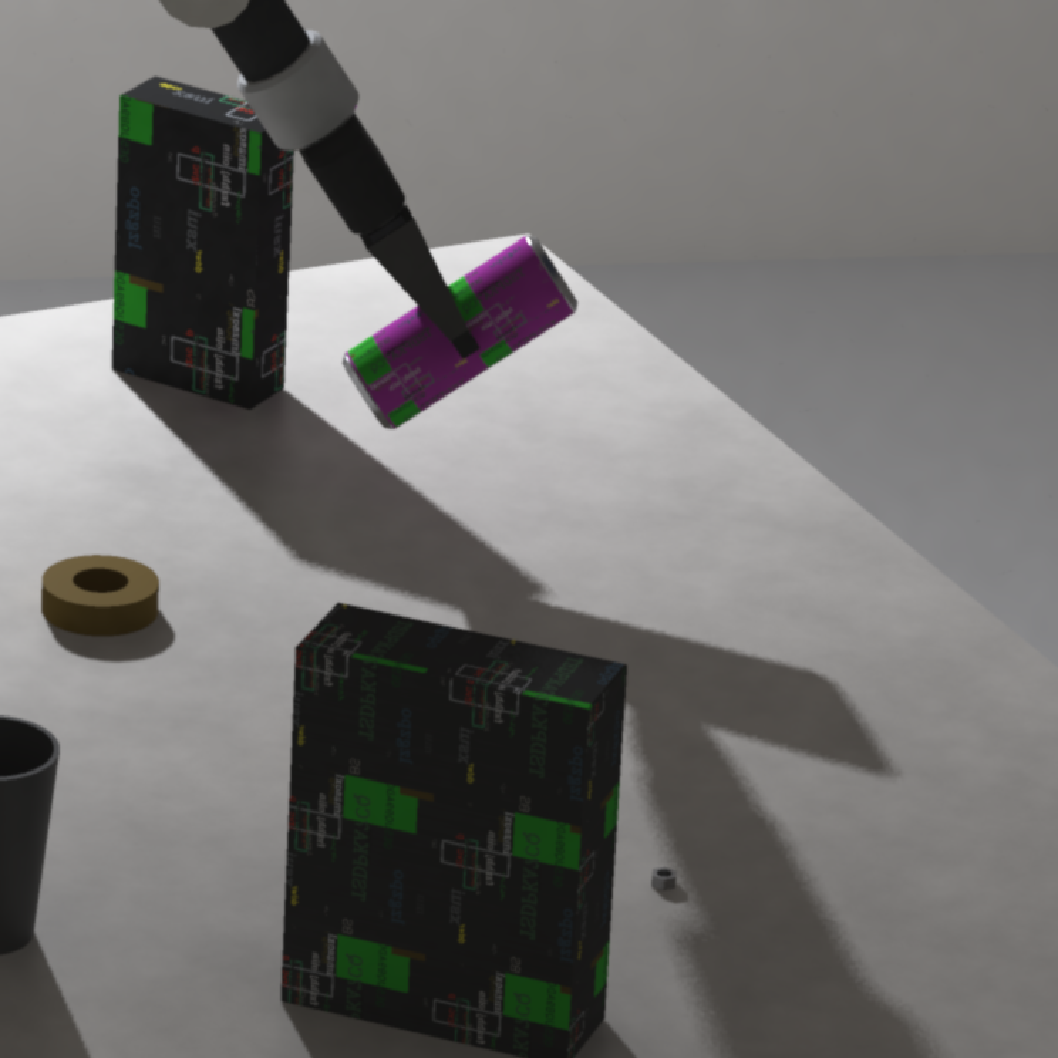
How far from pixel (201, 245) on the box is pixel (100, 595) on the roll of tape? Approximately 0.33m
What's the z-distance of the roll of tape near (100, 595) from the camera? Approximately 4.35m
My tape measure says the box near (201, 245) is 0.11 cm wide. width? Roughly 0.11m. The 0.11 cm figure must have the wrong number or unit.
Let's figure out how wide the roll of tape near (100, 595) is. Approximately 0.07m
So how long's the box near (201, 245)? Approximately 0.19m
